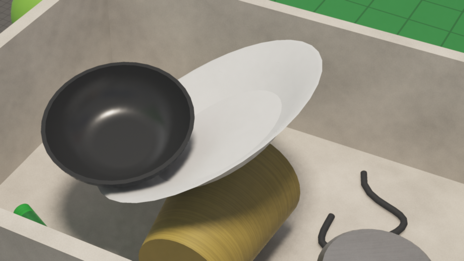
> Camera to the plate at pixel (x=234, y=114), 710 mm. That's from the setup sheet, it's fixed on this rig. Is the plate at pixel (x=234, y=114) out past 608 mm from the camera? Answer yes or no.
yes
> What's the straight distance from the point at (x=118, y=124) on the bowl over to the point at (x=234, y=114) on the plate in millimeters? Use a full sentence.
The 3D distance between the point at (x=118, y=124) on the bowl and the point at (x=234, y=114) on the plate comes to 108 mm.
